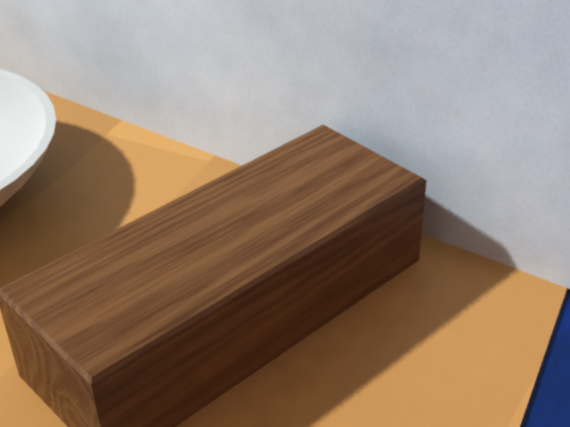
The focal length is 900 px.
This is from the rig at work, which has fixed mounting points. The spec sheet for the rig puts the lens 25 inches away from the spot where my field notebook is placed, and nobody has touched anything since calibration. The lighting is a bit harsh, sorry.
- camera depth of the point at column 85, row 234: 10.7 inches
